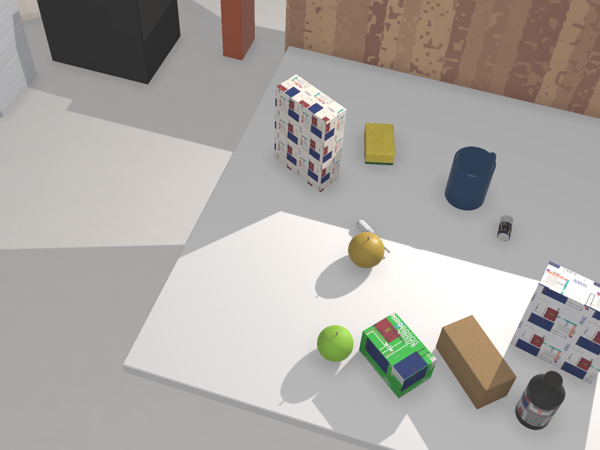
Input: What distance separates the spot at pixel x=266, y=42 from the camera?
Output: approx. 3.34m
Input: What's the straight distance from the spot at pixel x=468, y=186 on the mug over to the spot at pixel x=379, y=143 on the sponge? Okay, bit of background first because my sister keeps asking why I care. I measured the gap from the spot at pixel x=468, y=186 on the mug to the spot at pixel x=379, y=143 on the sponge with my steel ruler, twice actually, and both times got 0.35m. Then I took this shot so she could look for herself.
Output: 0.35m
